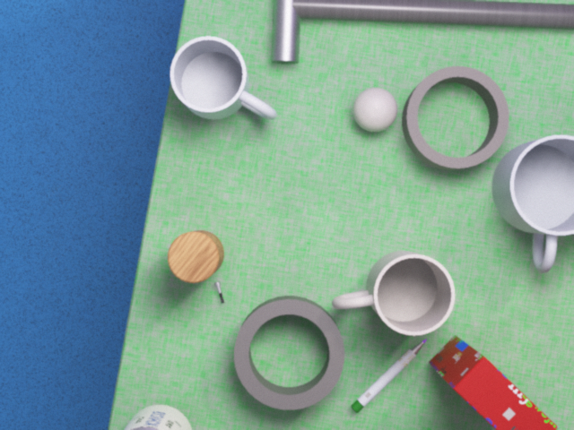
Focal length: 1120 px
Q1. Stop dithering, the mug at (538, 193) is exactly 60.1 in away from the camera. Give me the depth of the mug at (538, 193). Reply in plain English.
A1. From what you told me, 60.1 in.

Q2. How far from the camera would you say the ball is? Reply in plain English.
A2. It's 58 in away.

